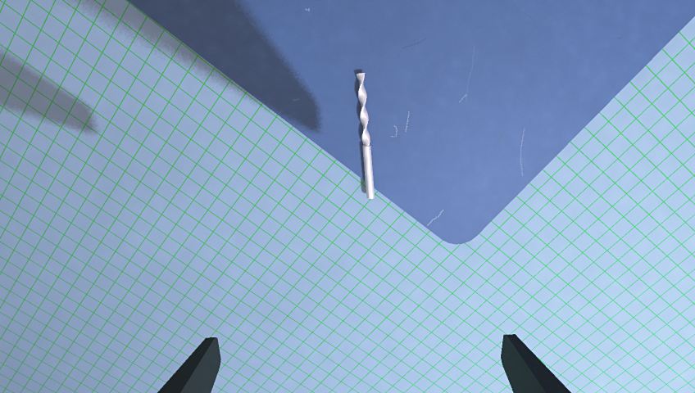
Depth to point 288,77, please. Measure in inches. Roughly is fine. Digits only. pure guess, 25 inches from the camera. 8
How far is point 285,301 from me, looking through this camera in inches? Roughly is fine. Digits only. 10
